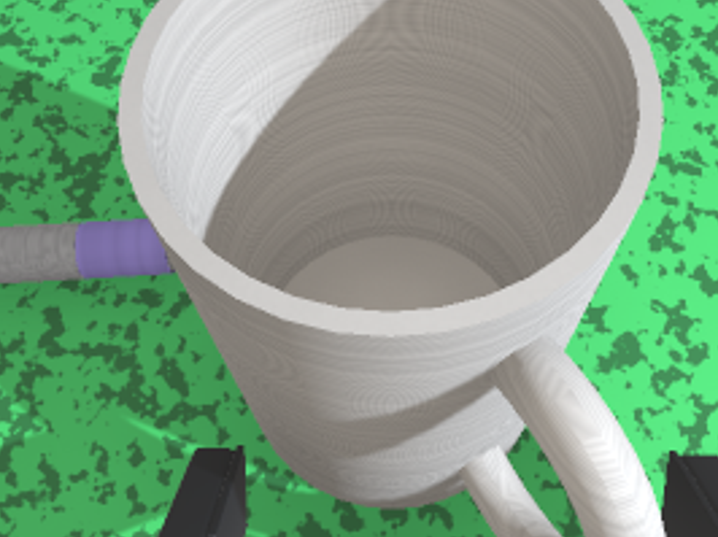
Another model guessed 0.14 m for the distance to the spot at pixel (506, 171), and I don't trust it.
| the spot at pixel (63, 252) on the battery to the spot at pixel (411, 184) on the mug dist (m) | 0.086 |
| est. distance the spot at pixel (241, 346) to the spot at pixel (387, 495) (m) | 0.073 |
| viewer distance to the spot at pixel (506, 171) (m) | 0.168 |
